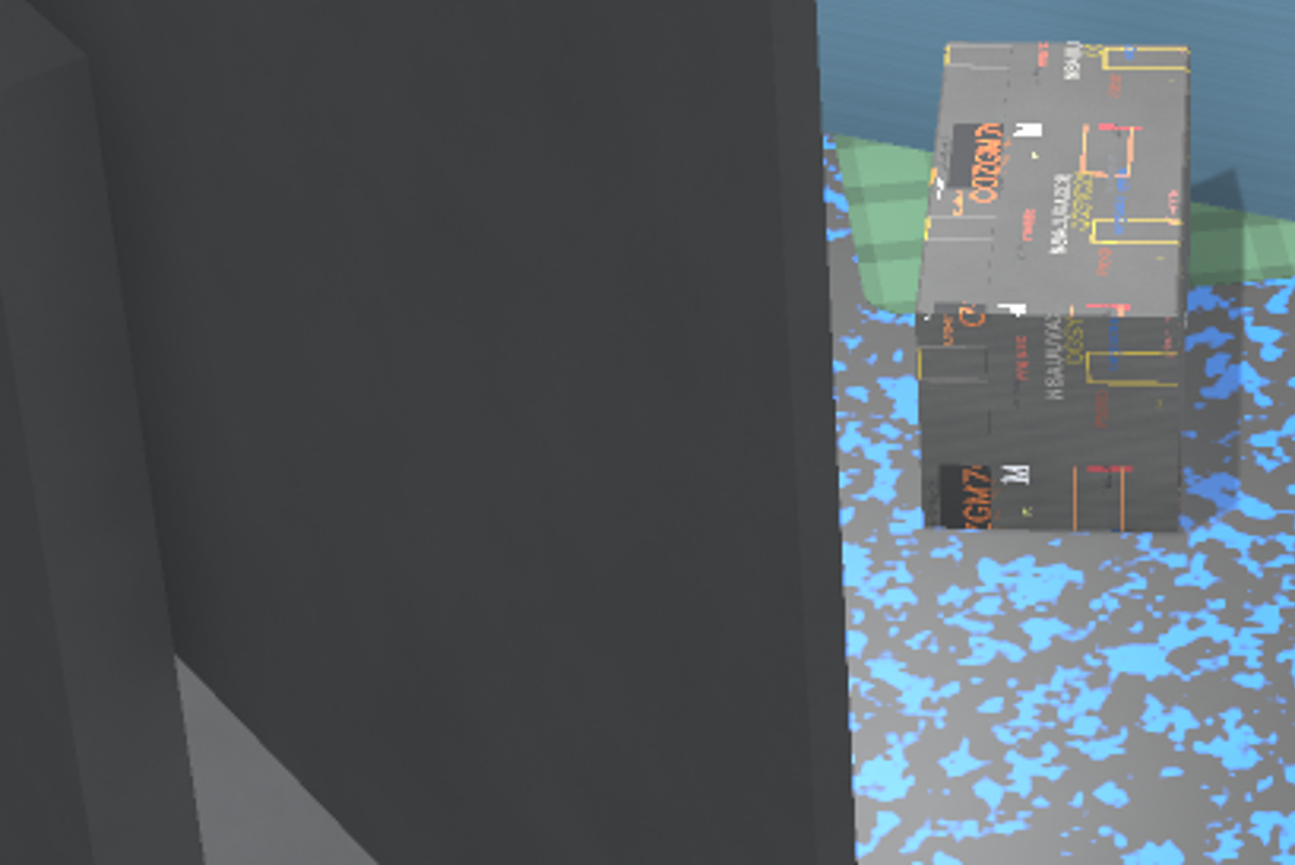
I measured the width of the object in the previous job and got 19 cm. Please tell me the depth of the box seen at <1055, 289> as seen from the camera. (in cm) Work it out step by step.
Real span ~ 6.6 cm
Opposite edges: (920, 284), (1186, 289)
Apparent span = sqrt((1186 - 920)**2 + (289 - 284)**2) = 266 px
Focal length ~ 5030 px
Depth = focal length * real span / apparent span = 5030 * 6.6 / 266 = 124.8 cm
